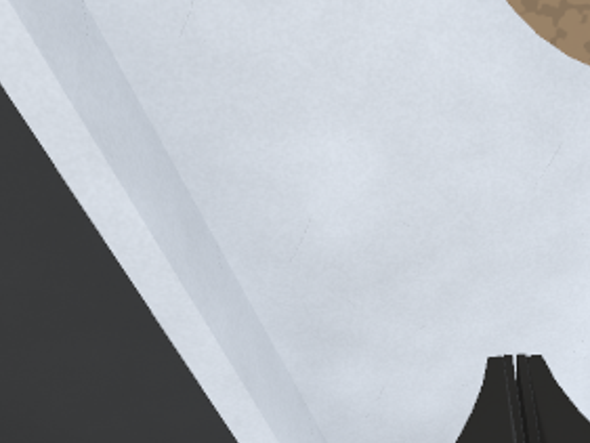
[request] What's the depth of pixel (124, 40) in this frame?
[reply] It's roughly 13.1 cm from the lens.
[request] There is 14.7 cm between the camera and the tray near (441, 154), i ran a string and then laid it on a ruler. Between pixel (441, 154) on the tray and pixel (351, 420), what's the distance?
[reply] It comes to 7.9 cm.
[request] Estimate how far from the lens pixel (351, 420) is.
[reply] Depth: 19.3 cm.
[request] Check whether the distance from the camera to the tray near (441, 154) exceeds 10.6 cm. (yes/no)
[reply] yes
